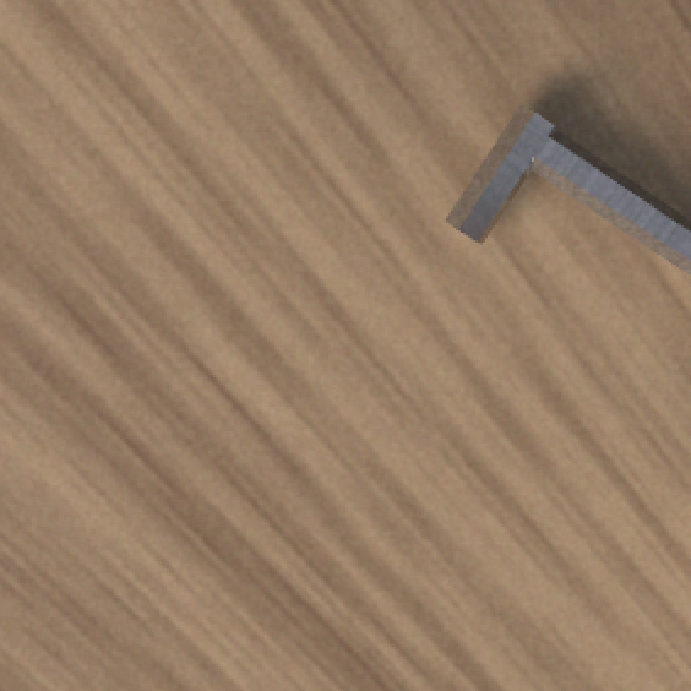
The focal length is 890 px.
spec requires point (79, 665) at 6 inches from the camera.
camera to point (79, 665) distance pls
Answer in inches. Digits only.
6.5
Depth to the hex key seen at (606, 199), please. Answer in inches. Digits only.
5.5
